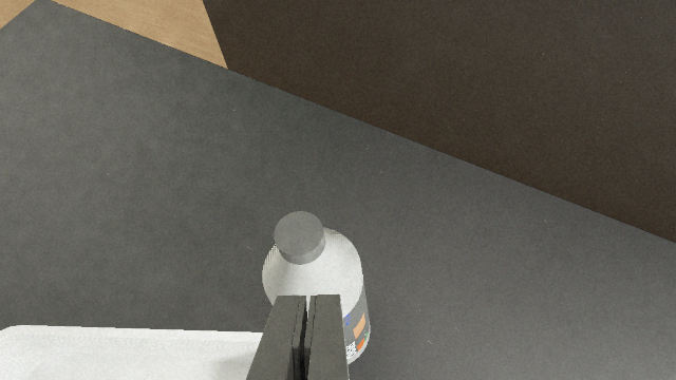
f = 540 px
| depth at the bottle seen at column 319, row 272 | 337 millimeters. |
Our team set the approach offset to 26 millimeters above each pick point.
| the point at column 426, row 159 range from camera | 565 millimeters. |
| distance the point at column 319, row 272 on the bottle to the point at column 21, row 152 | 469 millimeters. |
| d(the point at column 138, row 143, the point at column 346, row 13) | 452 millimeters. |
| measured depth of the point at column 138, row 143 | 616 millimeters. |
